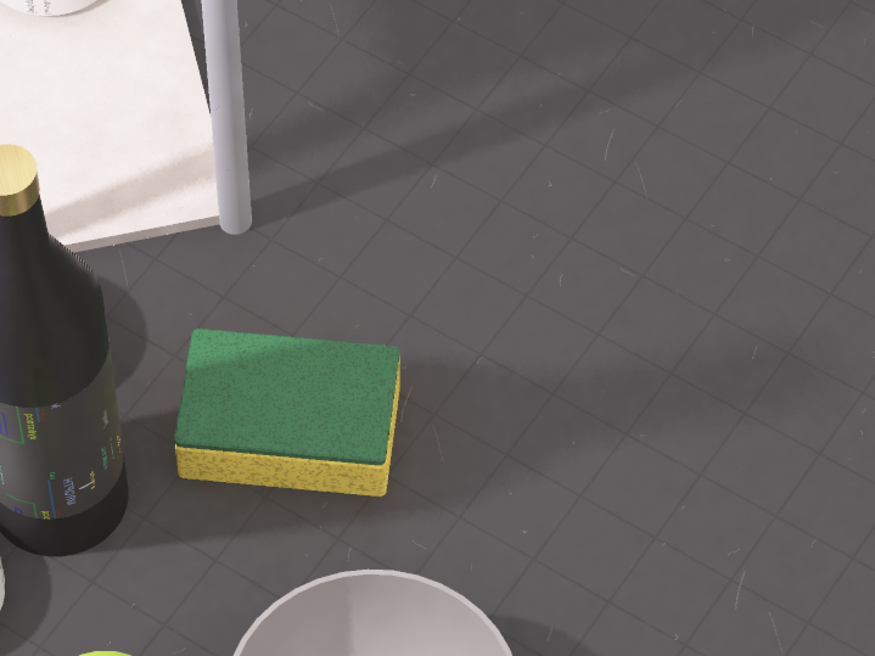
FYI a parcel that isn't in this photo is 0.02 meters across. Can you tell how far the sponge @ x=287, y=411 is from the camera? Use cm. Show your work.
Physical span ≈ 8.2 cm
Edges: (280, 486), (294, 338)
Span in the image = sqrt((294 - 280)^2 + (486 - 338)^2) = 149 px
Focal length ≈ 3560 px
Depth = focal length * physical span / span in the image = 3560 * 8.2 / 149 = 195.9 cm
